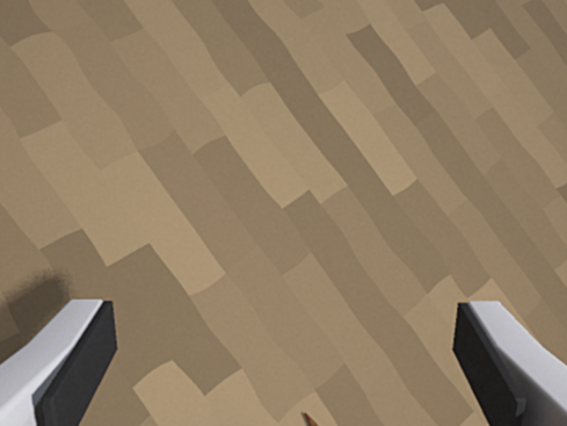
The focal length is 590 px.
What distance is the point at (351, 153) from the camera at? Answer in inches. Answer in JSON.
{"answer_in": 20}

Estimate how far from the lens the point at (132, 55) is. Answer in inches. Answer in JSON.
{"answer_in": 18.4}

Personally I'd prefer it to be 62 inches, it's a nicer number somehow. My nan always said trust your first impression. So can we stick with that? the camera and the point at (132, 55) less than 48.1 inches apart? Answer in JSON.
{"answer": true}

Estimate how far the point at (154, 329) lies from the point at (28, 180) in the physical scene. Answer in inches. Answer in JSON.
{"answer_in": 5.3}

